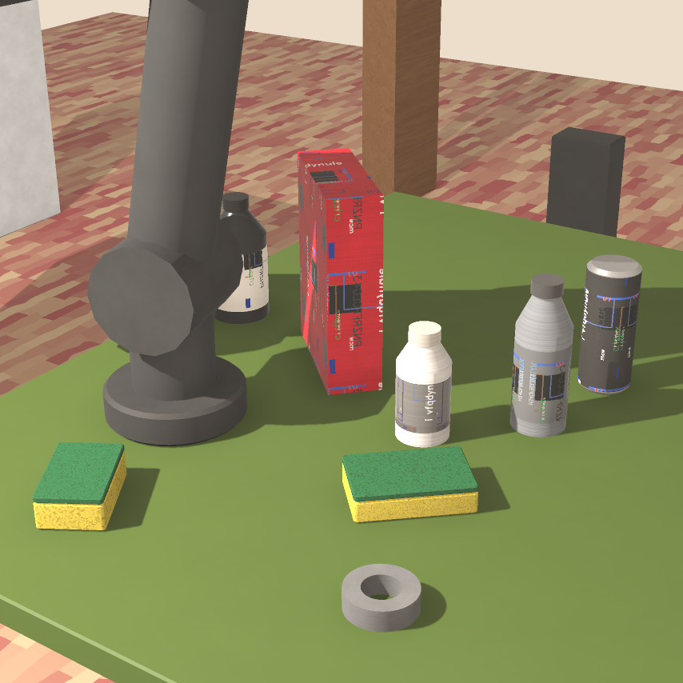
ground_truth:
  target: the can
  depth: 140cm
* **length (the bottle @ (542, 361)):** 17.6cm.
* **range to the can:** 140cm.
